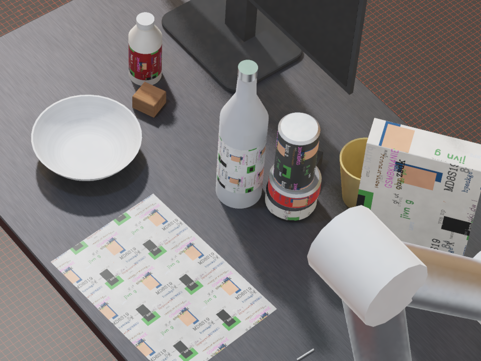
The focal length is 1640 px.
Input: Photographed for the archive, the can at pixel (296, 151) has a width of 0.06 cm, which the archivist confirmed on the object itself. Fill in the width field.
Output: About 0.06 meters, going by the photo. Is 0.06 cm a typo?
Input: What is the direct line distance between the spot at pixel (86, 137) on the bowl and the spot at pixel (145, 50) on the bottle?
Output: Around 0.18 meters, point to point.
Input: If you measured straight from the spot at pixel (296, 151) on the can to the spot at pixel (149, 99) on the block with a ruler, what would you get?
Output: My estimate is 0.35 meters.
